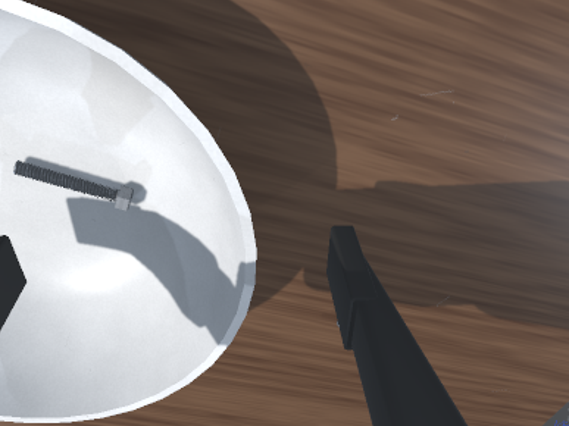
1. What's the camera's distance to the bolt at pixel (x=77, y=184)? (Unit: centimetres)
14.8 centimetres
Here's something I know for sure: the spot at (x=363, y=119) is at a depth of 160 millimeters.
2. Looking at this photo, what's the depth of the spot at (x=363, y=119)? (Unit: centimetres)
16 centimetres
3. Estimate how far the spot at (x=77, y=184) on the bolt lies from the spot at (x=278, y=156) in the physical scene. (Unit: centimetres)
7 centimetres
